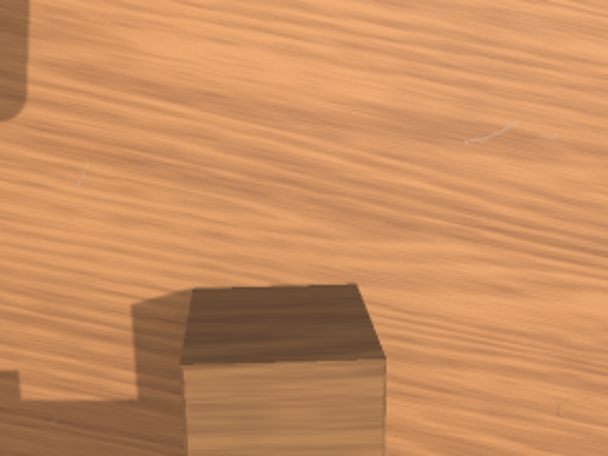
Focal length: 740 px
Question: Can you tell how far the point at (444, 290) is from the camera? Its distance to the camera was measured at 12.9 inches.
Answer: The camera is 12.9 inches from the point at (444, 290).

